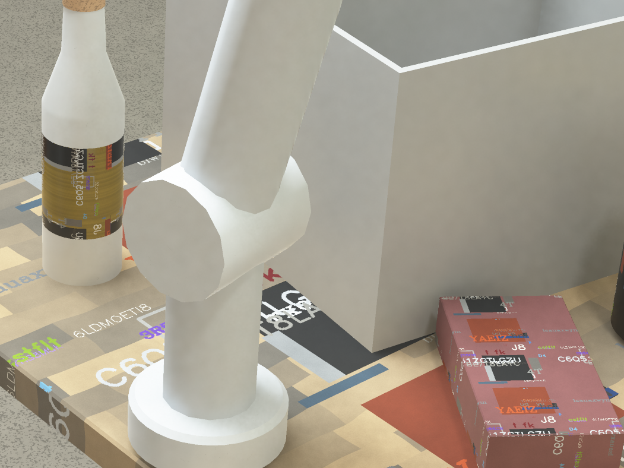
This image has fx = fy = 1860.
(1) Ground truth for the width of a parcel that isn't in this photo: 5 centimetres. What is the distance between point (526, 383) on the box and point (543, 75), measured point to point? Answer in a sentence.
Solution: A string stretched from point (526, 383) on the box to point (543, 75) would measure 22 centimetres.
